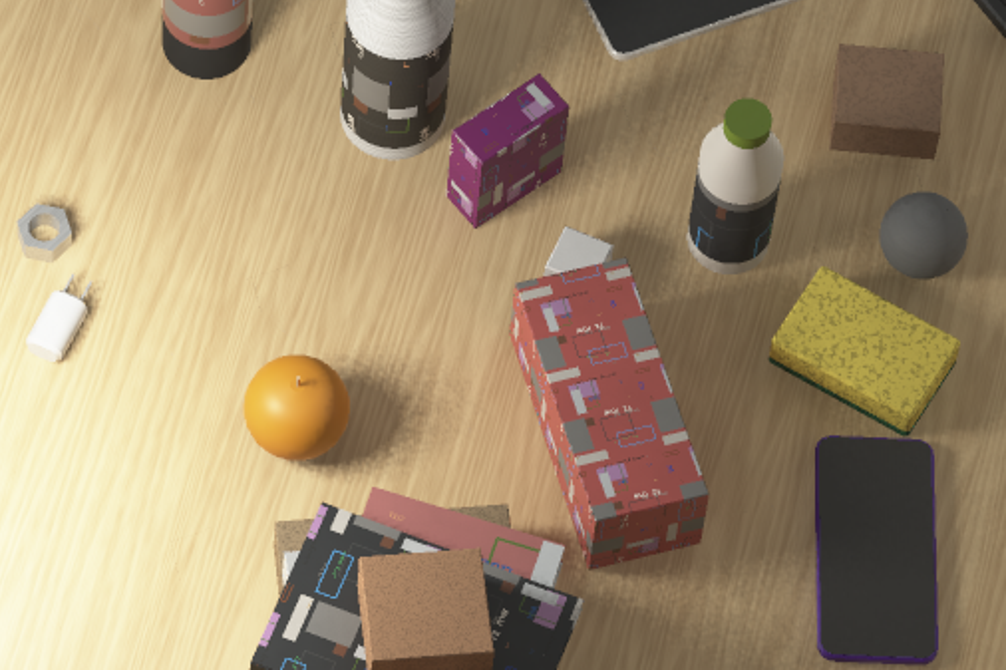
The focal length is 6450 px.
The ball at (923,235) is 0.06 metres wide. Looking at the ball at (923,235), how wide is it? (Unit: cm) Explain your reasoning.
Physical span = 6.0 cm, as given
There's nothing to calculate: the width is 6.0 cm.
